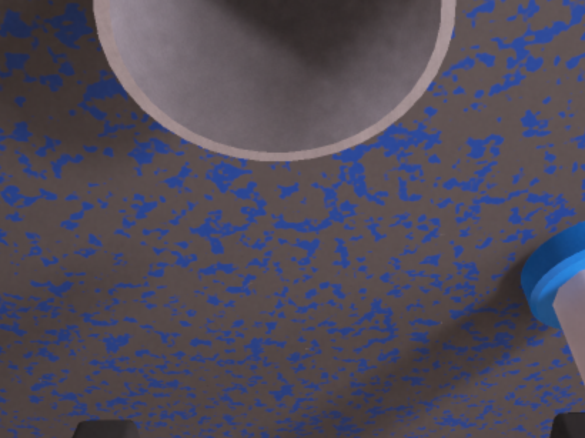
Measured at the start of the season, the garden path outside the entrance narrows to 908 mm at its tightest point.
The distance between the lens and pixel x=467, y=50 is 244 mm.
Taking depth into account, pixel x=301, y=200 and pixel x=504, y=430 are 345 mm apart.
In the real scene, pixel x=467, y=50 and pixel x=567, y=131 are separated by 73 mm, point to point.
